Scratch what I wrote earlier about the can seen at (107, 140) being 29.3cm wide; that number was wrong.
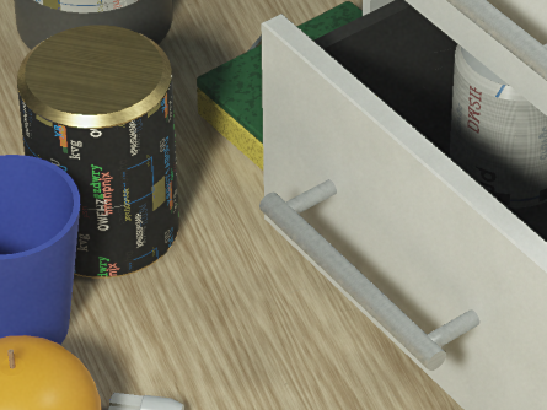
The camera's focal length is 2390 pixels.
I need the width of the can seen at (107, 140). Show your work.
Distance ≈ 115.5 cm
Edge pixels: (30, 156), (175, 146)
Size in pixels = √((175 - 30)² + (156 - 146)²) = 145 px
Actual size = distance × size in pixels / focal length = 115.5 × 145 / 2390 = 7.0 cm
